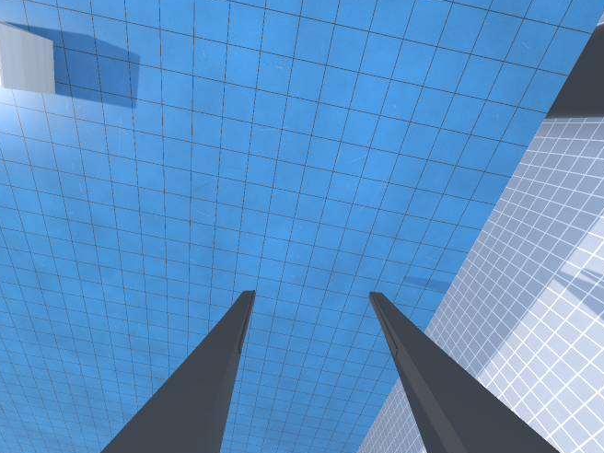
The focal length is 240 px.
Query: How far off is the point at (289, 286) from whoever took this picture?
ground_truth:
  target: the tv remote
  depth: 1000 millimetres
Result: 208 millimetres
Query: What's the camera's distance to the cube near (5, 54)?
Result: 122 millimetres
